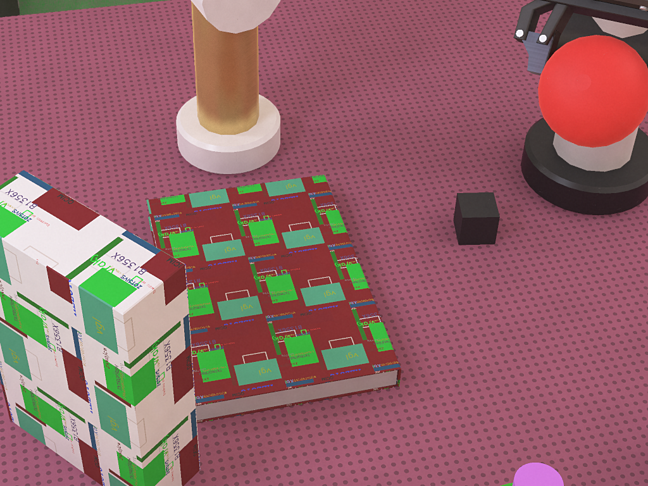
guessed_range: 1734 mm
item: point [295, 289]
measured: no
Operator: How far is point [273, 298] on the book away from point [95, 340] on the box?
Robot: 267 mm
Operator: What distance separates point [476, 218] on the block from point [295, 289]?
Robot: 183 mm
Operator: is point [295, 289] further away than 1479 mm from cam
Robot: No
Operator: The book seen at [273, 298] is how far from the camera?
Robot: 1008 mm
